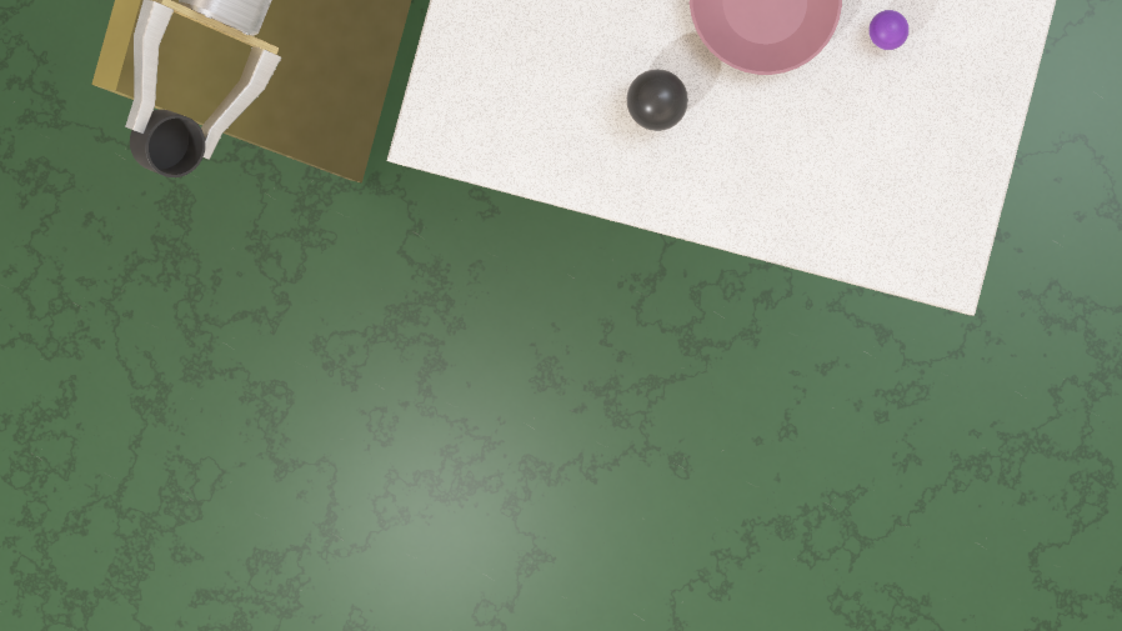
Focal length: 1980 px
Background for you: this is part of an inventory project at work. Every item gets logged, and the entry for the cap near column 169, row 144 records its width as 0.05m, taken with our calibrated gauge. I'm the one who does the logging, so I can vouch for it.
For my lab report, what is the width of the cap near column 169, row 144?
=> 0.05m wide.
